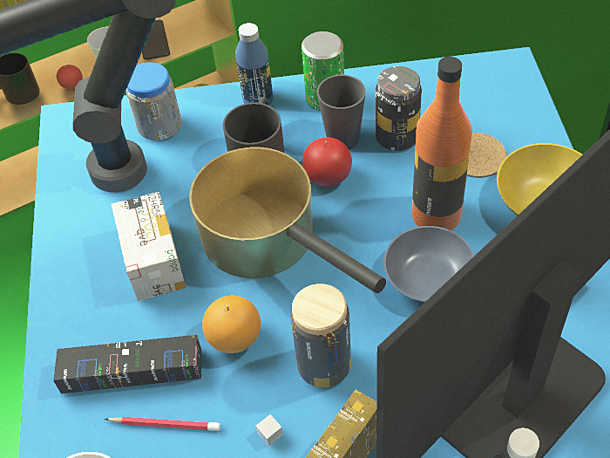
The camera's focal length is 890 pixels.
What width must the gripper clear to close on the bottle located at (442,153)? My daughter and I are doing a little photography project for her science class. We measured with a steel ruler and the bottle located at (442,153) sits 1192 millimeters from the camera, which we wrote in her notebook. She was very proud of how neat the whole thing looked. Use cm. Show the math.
Distance = 119.2 cm (given)
Endpoints: (416, 140), (470, 145)
Apparent size = √((470 - 416)² + (145 - 140)²) = 54 px
Actual size = distance × apparent size / focal length = 119.2 × 54 / 890 = 7.2 cm
